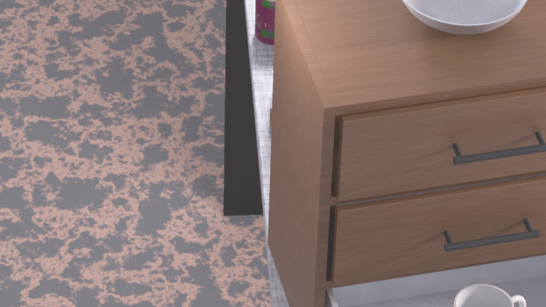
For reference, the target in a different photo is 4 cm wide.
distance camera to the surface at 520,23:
313 cm.
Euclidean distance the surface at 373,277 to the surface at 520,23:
42 cm.
